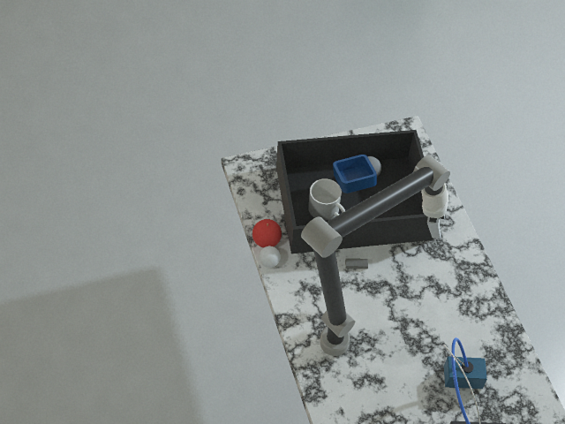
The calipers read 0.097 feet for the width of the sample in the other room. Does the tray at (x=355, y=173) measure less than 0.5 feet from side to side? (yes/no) Yes
